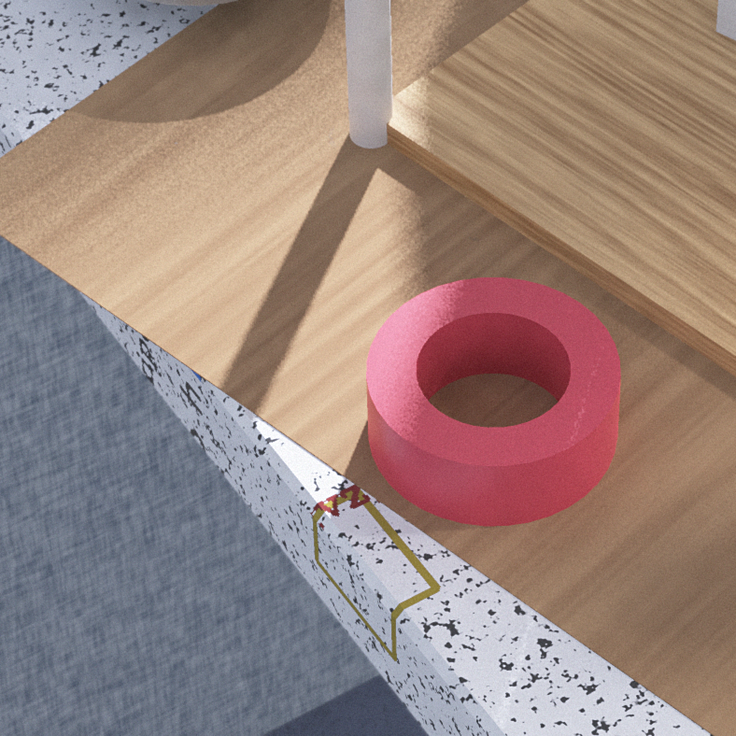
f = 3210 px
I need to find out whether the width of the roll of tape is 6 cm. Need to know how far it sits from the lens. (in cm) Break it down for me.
Real size ~ 5.1 cm
Endpoints: (367, 401), (618, 401)
Size in the image = 618 - 367 = 251 px
Depth = focal length * real size / size in the image = 3210 * 5.1 / 251 = 65.2 cm
